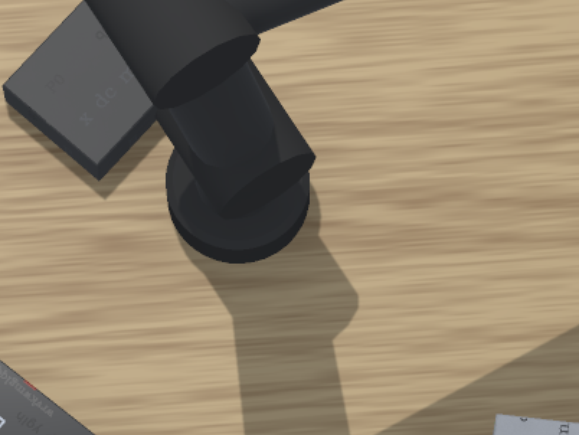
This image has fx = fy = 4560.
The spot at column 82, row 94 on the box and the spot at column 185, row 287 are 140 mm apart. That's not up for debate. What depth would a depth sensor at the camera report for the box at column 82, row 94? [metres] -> 2.93 m
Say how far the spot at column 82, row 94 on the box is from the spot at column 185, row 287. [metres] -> 0.14 m
